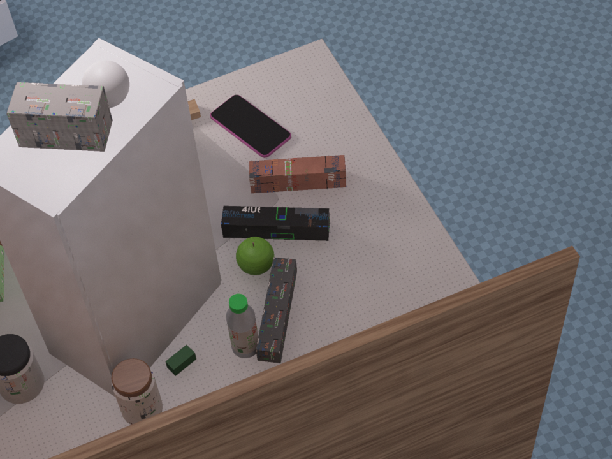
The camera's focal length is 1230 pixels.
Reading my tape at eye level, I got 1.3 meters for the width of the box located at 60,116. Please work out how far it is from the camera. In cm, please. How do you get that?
1.3 meters can't be right, so I'll go by the picture.
Physical size ≈ 8.9 cm
Endpoints: (58, 149), (61, 84)
Apparent size = √((61 − 58)² + (149 − 84)²) = 65 px
Depth = focal length × physical size / apparent size = 1230 × 8.9 / 65 = 168.4 cm
